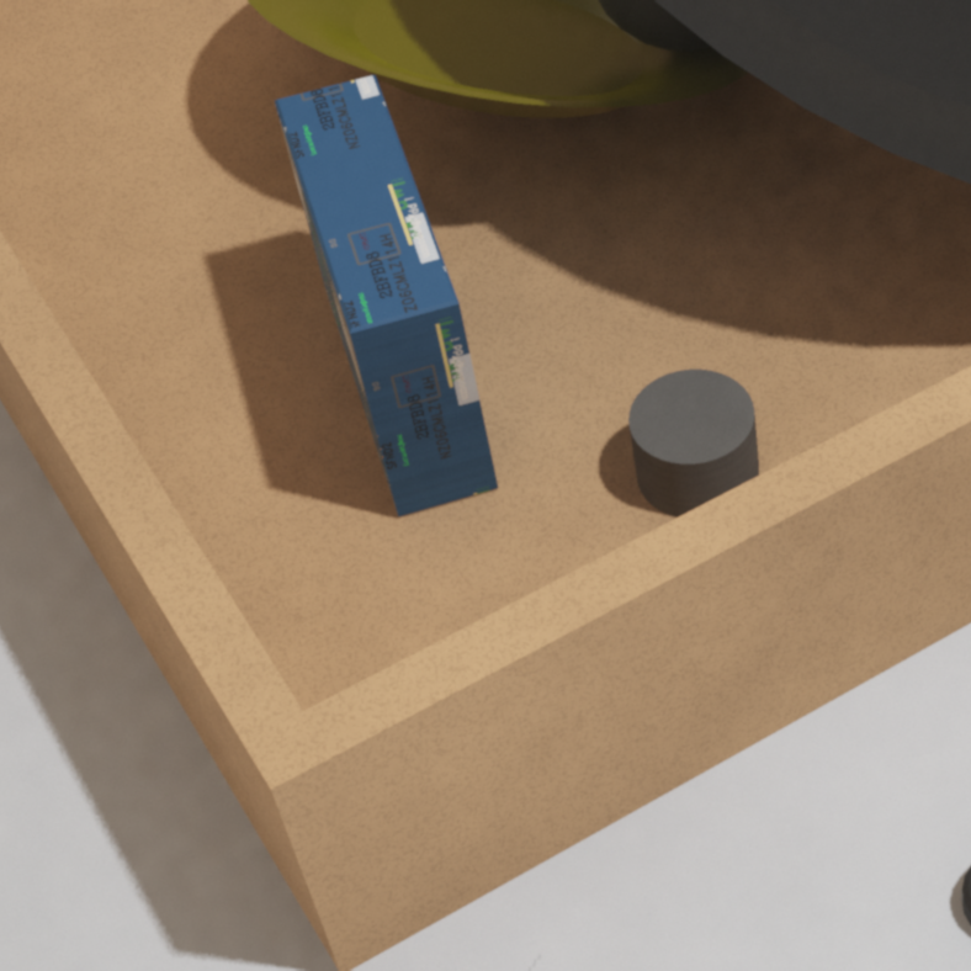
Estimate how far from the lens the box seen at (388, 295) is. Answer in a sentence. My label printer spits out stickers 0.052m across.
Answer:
The z-distance from the camera to the box seen at (388, 295) is 0.571m.
